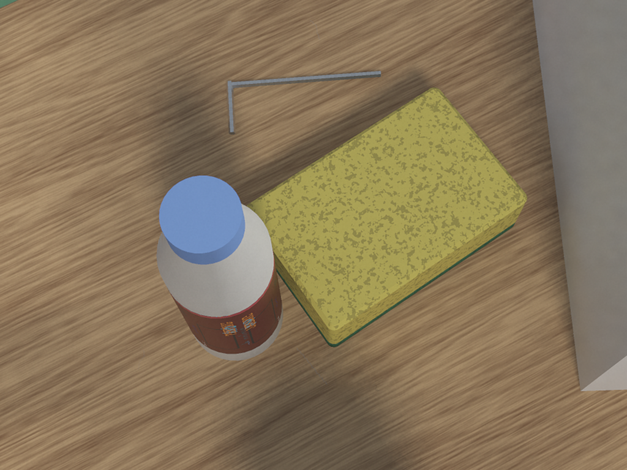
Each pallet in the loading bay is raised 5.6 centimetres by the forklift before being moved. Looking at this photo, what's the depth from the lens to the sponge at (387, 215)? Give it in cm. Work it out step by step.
True span ≈ 8.0 cm
Edge pixels: (341, 145), (433, 280)
Span in the image = √((433 − 341)² + (280 − 145)²) = 163 px
Focal length ≈ 980 px
Distance = focal length × true span / span in the image = 980 × 8.0 / 163 = 48.1 cm
